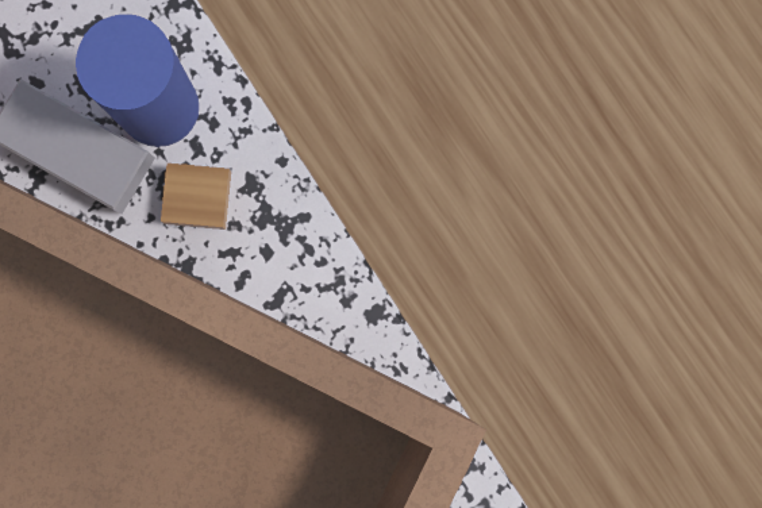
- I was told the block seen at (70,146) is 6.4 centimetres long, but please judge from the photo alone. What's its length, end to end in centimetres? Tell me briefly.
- About 5.6 centimetres.
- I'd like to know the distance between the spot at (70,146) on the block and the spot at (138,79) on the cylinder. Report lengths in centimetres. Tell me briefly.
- Roughly 7.1 centimetres.
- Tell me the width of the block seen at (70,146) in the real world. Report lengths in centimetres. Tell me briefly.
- It measures about 2.4 centimetres.
